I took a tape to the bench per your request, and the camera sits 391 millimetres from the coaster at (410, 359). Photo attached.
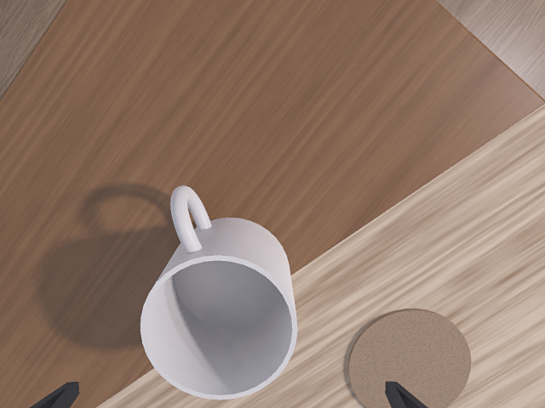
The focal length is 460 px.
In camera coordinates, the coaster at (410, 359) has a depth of 391 millimetres.
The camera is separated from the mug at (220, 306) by 379 millimetres.
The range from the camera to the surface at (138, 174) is 360 millimetres.
